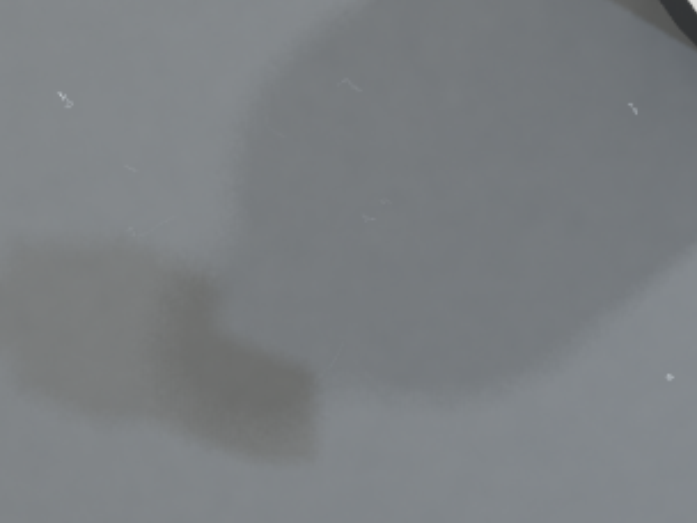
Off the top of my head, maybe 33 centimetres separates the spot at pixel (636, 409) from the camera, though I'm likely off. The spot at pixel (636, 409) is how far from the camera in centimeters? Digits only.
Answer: 24.3
